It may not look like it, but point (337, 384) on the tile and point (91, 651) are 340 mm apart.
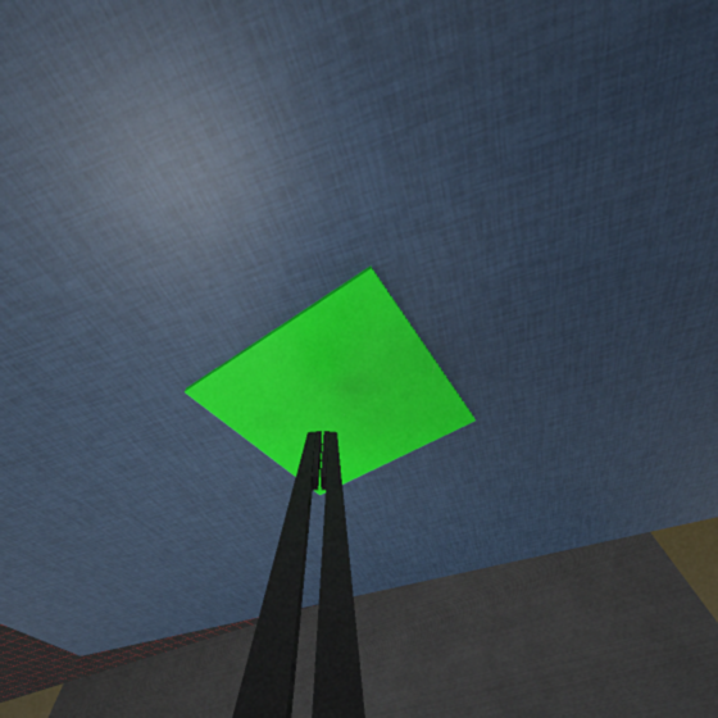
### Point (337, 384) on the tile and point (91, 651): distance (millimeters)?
340

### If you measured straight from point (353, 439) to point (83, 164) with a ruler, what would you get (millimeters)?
134

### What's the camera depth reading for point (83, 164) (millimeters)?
100

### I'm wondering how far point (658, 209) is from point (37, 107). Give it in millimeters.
181

